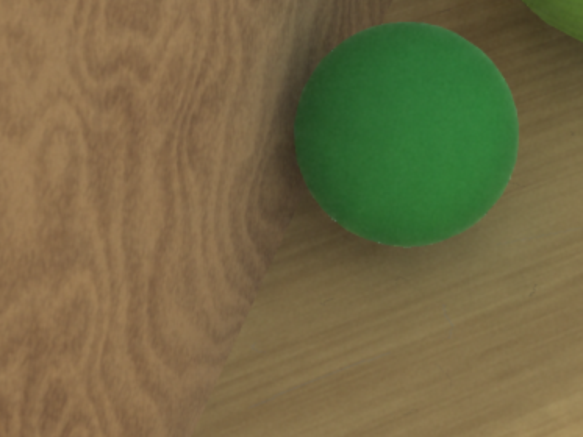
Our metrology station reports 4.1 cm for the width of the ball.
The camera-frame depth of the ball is 31.5 cm.
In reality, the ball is 4.1 cm wide.
